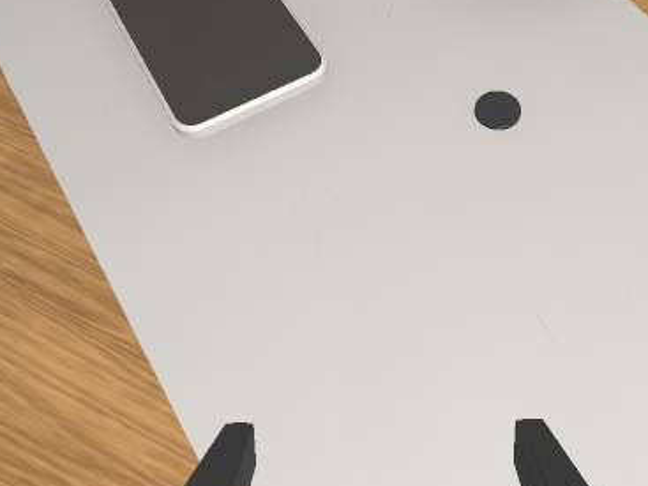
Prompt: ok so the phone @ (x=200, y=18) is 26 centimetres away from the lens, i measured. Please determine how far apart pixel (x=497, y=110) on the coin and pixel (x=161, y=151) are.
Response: About 11.1 centimetres.

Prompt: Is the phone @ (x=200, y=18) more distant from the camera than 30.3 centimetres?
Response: No.

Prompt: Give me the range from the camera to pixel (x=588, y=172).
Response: About 22.2 centimetres.

